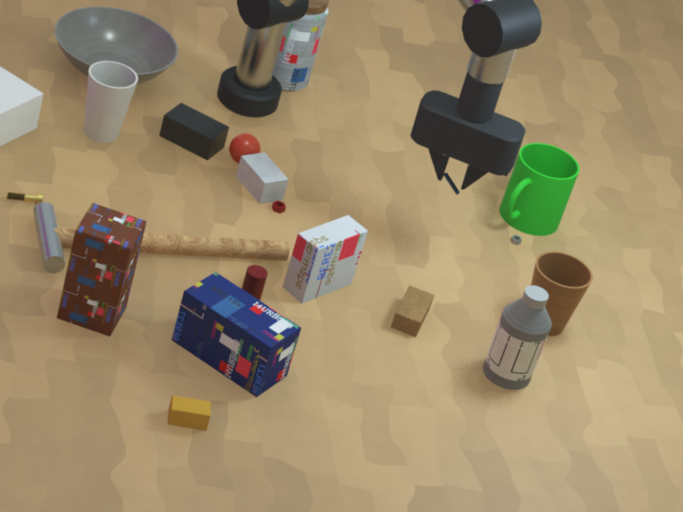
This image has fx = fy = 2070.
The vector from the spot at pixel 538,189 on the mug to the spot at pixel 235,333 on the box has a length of 2 ft.
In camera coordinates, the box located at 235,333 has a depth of 8 ft.
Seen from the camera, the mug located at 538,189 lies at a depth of 9 ft.
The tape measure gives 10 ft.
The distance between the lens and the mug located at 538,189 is 10 ft.
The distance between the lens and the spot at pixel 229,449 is 8 ft.
